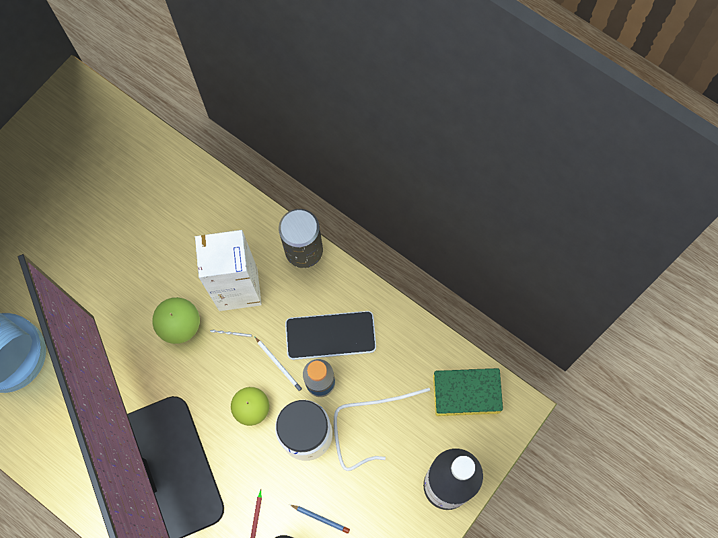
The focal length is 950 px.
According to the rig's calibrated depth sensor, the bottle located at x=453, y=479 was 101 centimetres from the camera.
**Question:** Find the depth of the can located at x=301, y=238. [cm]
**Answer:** 120

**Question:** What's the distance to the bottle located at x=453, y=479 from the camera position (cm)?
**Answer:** 101

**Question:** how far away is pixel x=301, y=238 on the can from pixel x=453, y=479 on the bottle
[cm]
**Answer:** 37

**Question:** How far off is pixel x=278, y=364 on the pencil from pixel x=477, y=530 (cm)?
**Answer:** 65

